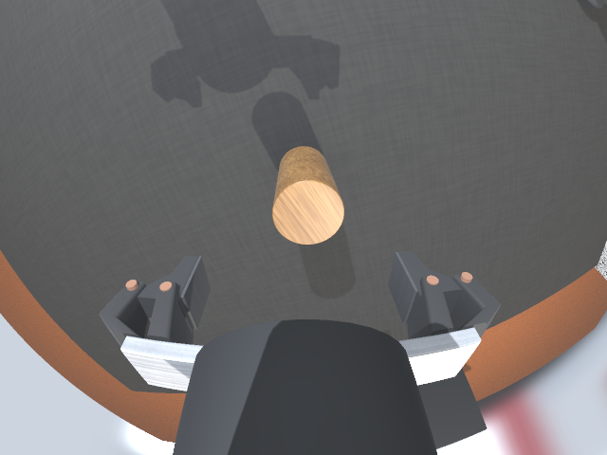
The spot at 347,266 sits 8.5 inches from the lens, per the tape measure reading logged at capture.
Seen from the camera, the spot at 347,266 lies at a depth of 8.5 inches.
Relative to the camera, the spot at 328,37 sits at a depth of 5.1 inches.
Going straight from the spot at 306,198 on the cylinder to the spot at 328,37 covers 4.1 inches.
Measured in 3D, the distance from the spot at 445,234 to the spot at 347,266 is 3.5 inches.
